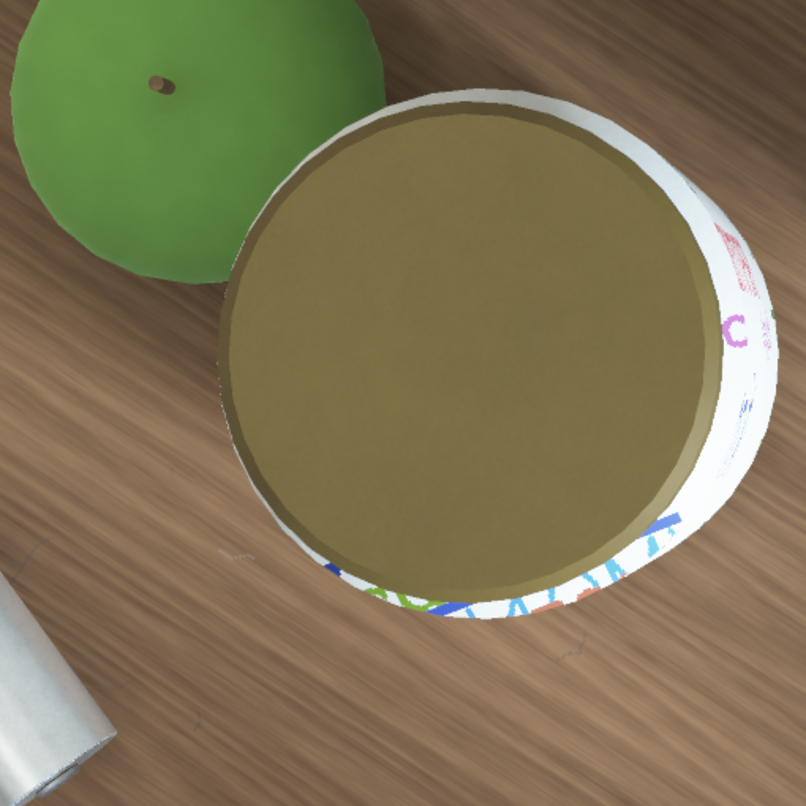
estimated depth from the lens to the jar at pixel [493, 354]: 59.2 cm
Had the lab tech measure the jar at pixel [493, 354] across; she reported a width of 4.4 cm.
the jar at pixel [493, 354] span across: 4.4 cm
